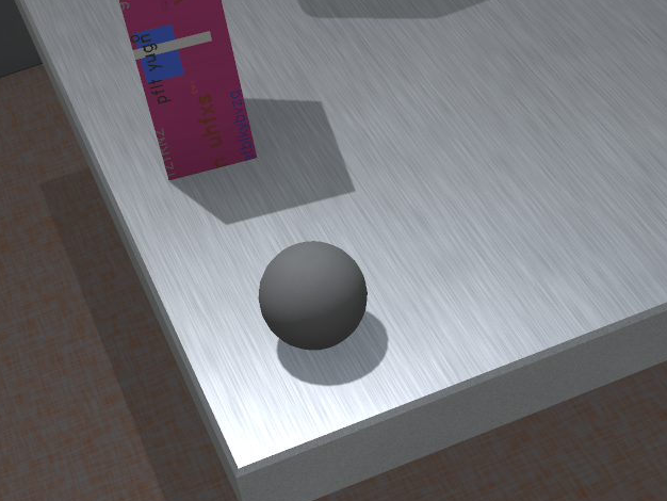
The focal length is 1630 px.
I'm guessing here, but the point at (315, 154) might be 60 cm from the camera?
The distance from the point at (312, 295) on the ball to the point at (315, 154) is 13 cm.
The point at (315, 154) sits 69 cm from the camera.
